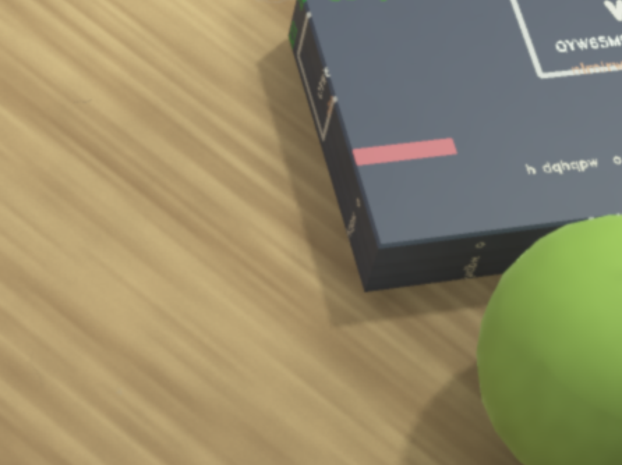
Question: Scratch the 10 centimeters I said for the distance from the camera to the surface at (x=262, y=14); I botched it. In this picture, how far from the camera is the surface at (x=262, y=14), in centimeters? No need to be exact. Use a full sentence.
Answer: The scene depth at the surface at (x=262, y=14) is 62 centimeters.

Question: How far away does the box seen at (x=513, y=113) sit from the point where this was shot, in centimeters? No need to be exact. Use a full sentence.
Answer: The distance between the lens and the box seen at (x=513, y=113) is 59 centimeters.

